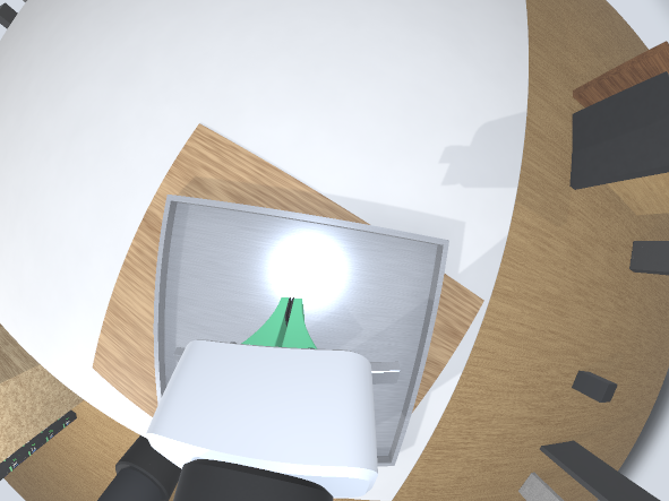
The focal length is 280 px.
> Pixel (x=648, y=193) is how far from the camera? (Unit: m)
0.948 m
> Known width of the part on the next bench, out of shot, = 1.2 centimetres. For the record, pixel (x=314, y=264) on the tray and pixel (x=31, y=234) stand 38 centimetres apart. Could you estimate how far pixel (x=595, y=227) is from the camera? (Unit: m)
1.084 m
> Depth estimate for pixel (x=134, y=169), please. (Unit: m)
0.22 m
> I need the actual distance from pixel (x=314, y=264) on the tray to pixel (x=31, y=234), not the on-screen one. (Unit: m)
0.38 m
